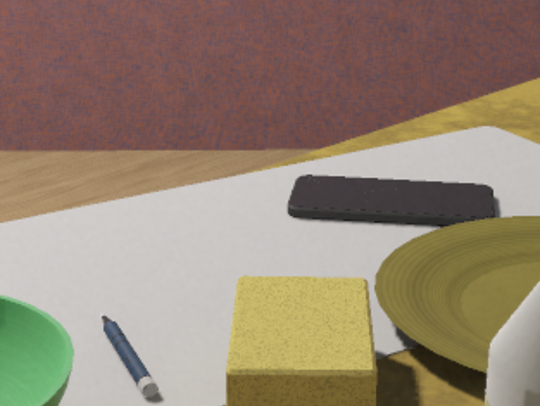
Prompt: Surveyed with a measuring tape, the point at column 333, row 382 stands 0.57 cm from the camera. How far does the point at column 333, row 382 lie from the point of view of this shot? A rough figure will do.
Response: 0.57 cm can't be right. It looks like about 0.57 m.

